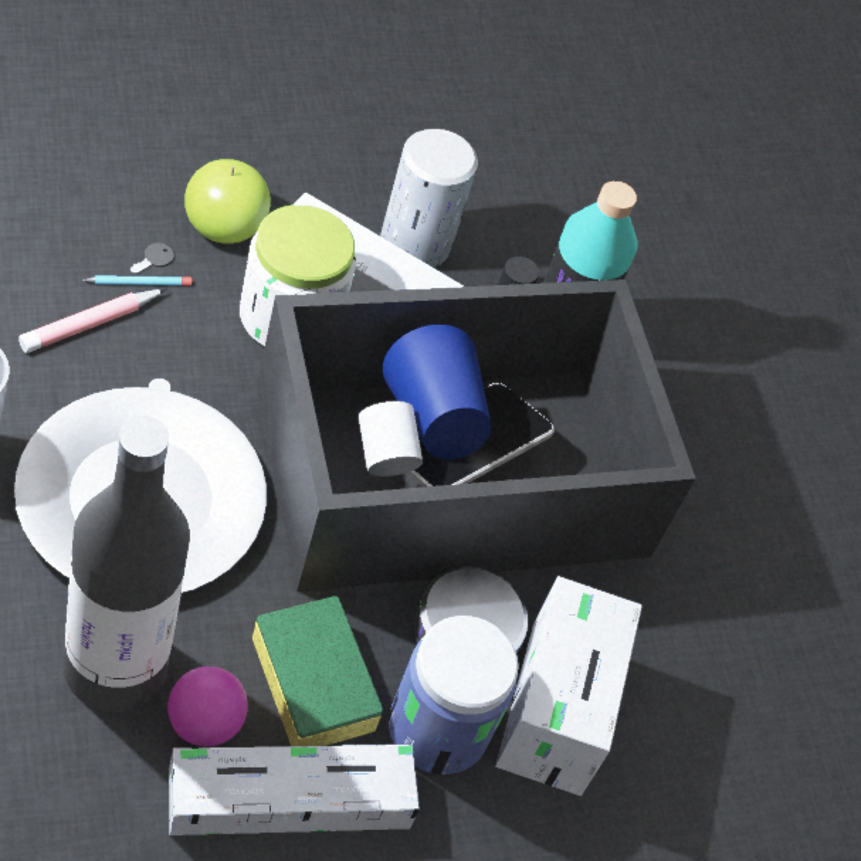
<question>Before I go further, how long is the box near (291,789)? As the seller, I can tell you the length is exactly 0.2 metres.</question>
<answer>0.2 metres.</answer>
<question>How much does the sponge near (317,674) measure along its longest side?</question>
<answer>0.12 metres.</answer>
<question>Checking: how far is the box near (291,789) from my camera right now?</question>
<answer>1.42 metres.</answer>
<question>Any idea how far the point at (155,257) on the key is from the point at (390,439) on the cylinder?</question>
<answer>0.37 metres.</answer>
